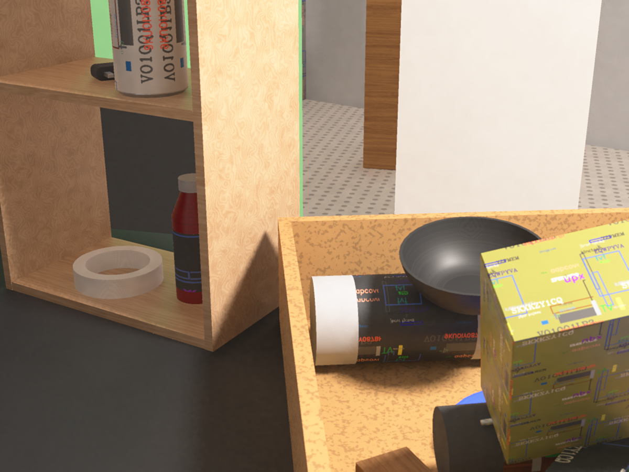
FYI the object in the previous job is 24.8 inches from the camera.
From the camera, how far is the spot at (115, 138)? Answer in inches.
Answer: 85.3 inches.
